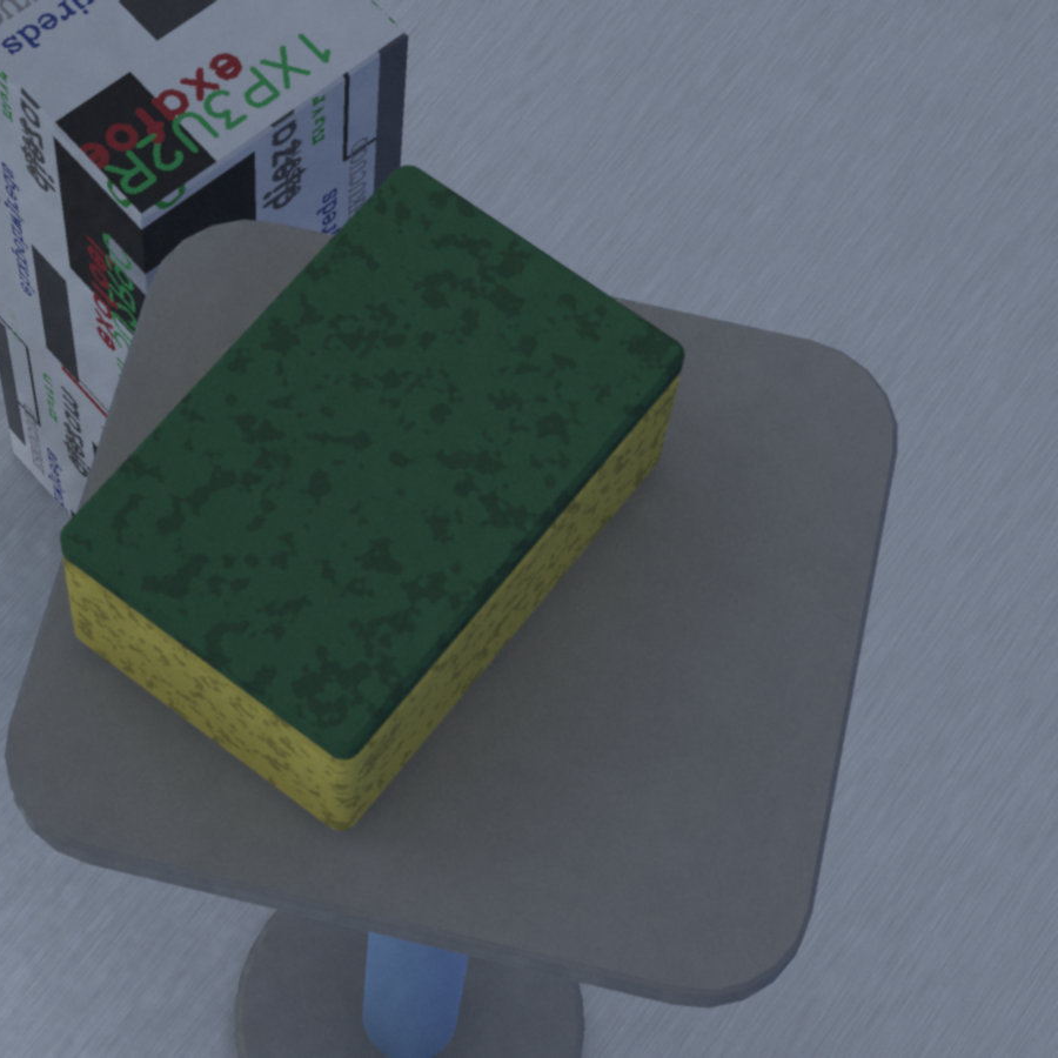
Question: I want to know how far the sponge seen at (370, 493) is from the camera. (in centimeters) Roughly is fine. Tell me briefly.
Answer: Around 47 cm.

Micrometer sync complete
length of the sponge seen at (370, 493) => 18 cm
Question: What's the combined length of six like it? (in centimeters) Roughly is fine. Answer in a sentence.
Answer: It works out to 108 cm.

